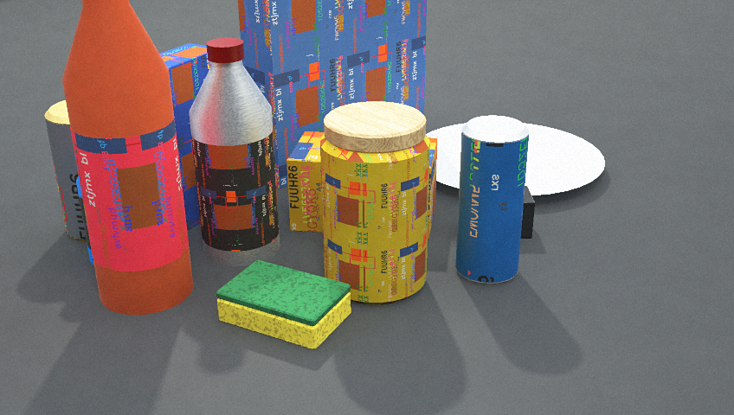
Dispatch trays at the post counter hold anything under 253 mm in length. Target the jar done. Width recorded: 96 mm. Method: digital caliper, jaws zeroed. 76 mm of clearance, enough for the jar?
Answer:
no
